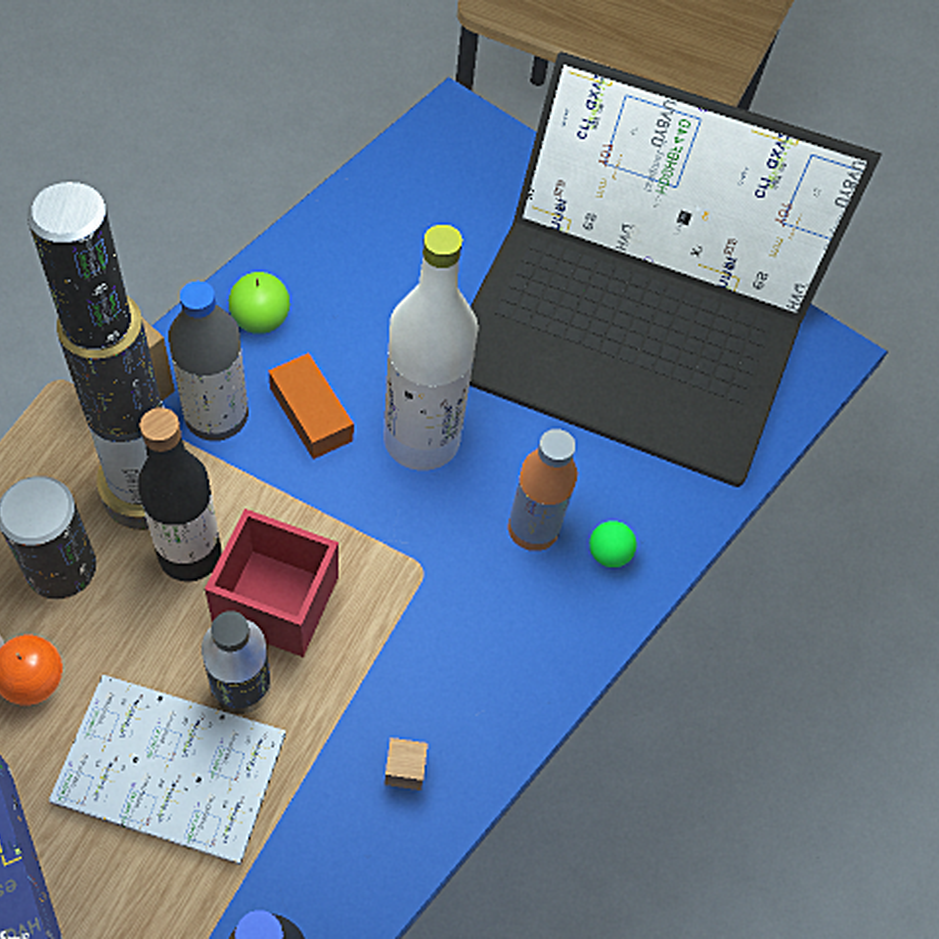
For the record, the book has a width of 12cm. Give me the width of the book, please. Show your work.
True span ≈ 12.0 cm (given)
Answer: 12.0 cm
